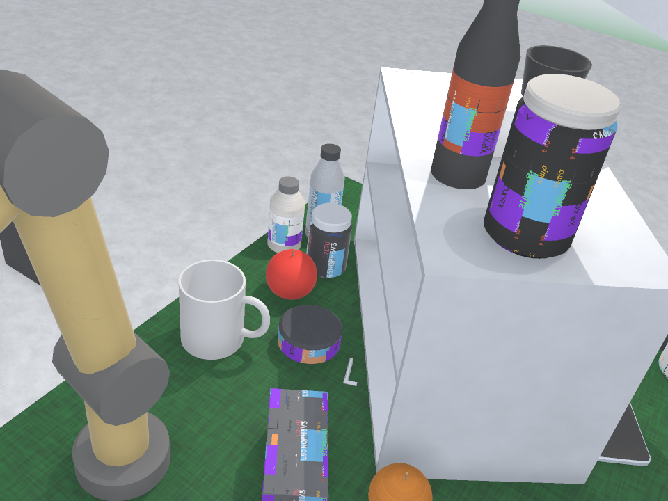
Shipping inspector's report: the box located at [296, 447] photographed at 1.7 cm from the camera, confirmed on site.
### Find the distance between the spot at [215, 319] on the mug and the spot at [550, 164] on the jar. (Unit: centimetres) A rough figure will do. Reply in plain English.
approx 46 cm

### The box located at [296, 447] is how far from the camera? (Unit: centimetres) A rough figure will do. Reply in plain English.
About 72 cm, going by the photo. Is 1.7 cm a typo?

